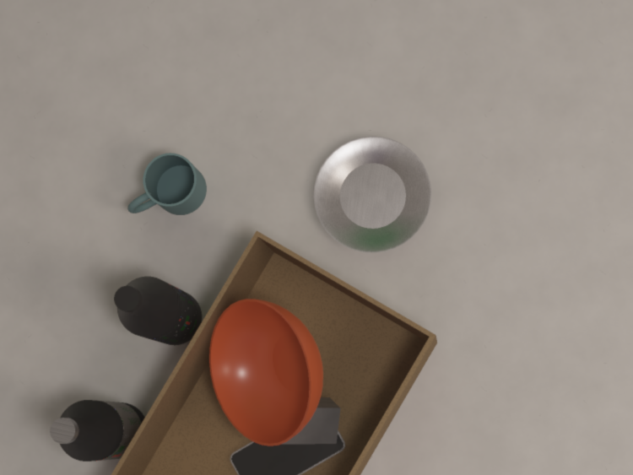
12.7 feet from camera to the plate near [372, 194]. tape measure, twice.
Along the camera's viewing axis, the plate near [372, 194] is 12.7 feet out.
